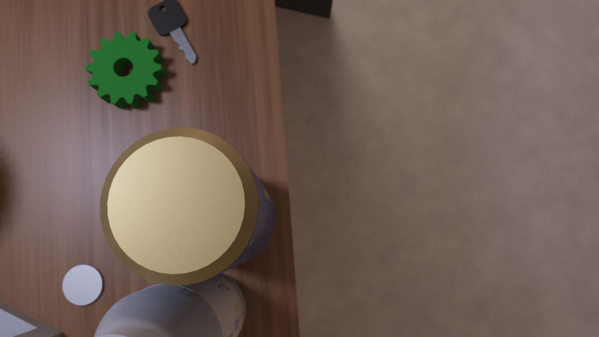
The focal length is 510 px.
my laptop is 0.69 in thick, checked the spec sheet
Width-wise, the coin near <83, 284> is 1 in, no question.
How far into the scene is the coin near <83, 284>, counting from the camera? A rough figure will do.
12 in
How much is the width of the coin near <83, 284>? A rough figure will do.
1 in
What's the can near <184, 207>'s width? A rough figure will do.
2 in
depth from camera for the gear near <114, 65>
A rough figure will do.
13 in
